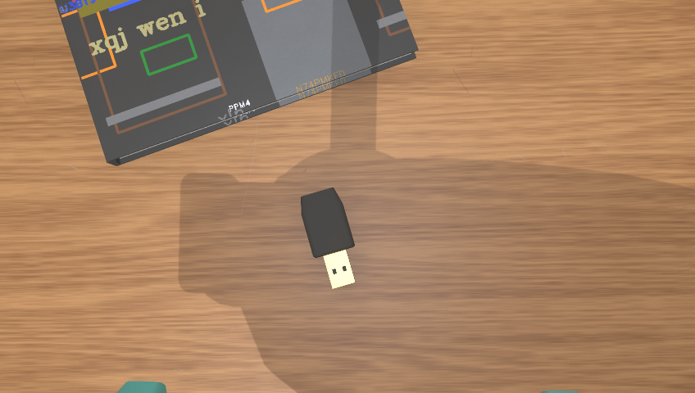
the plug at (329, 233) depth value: 201 millimeters
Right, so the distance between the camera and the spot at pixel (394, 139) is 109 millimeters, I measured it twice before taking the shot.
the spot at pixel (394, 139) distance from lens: 109 millimeters
